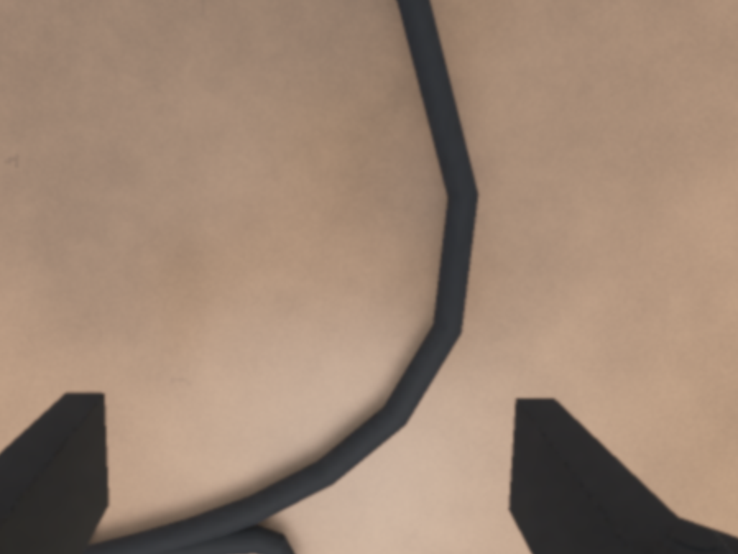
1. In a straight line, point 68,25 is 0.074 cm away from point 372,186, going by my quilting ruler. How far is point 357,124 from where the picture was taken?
Roughly 0.167 metres
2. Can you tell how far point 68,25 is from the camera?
Roughly 0.16 metres
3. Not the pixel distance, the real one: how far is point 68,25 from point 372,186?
That 0.074 cm doesn't fit this picture. I'd estimate 0.074 metres.
